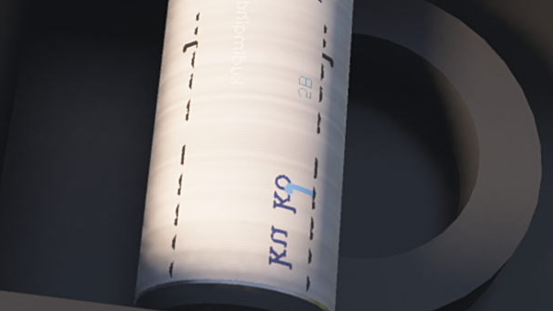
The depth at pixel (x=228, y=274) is 39.1 centimetres.
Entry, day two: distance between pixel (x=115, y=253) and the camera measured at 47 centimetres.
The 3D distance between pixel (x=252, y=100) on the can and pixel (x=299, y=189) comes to 2.7 centimetres.
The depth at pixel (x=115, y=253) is 47 centimetres.
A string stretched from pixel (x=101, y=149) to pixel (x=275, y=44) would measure 9.1 centimetres.
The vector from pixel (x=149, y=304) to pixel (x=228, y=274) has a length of 2.6 centimetres.
